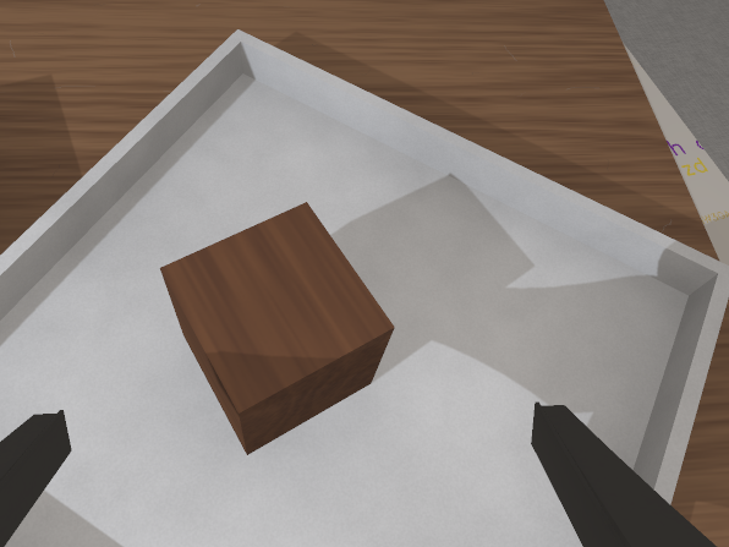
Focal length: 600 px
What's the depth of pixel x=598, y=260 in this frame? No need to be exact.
23 centimetres or so.
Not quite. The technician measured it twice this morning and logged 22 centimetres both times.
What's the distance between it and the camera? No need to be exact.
Using the given value, 22 centimetres.
